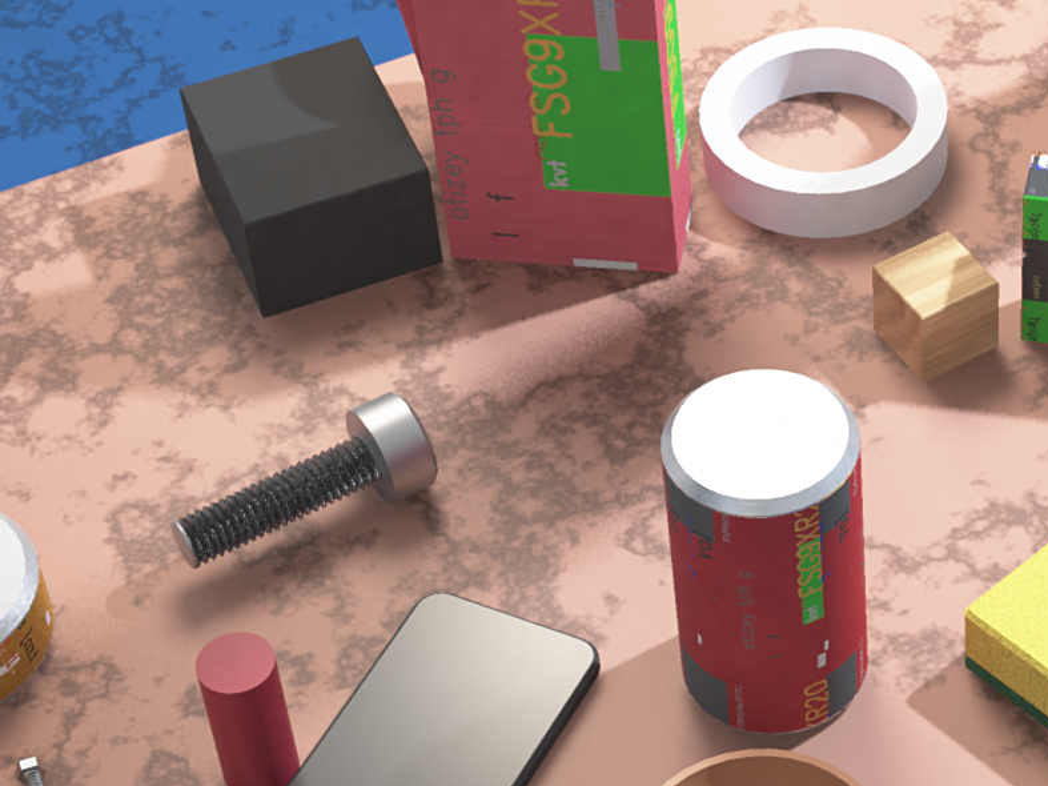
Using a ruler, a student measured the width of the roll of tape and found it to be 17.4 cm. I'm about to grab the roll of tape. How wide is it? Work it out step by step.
Actual span = 17.4 cm (as stated)
Answer: 17.4 cm
